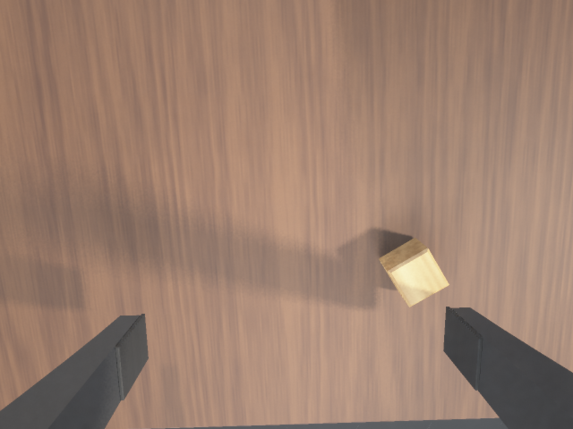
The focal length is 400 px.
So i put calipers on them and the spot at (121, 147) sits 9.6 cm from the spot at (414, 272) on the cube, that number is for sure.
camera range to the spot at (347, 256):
13.1 cm
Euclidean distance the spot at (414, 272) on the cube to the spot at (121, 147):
9.6 cm
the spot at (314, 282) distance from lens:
13.2 cm
